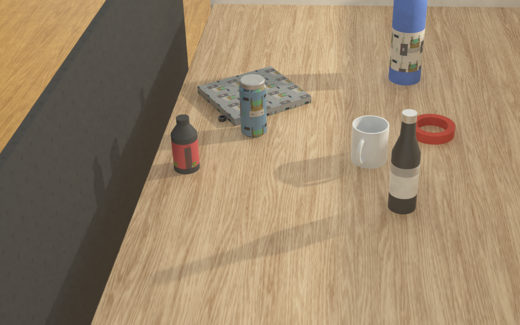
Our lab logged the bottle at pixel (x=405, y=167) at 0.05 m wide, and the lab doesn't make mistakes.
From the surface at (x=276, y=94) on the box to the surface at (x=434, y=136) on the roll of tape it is 0.38 m.
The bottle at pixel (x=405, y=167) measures 0.05 m across.
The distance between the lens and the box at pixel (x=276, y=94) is 1.83 m.
